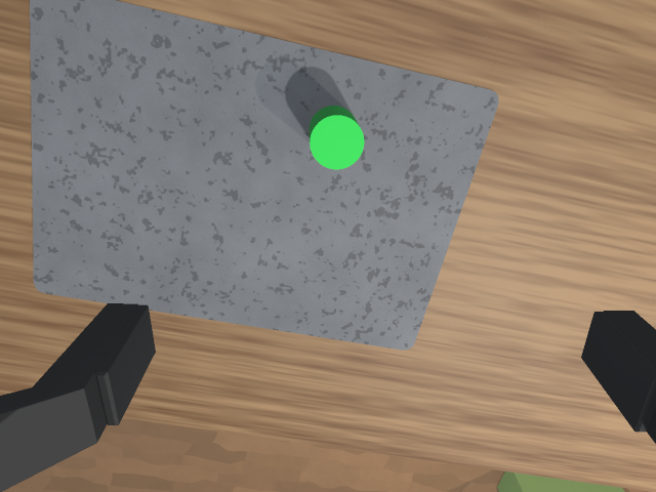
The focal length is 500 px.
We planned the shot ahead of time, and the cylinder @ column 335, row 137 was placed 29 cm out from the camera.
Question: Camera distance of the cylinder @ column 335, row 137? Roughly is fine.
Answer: 29 cm

